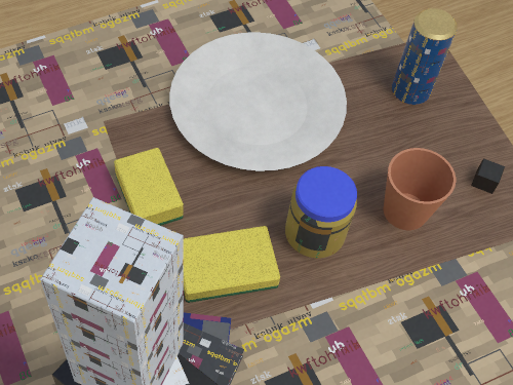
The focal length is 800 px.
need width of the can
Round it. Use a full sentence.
Measured across, the can comes to 5 centimetres.
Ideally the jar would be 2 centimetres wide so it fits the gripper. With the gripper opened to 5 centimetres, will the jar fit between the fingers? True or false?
false
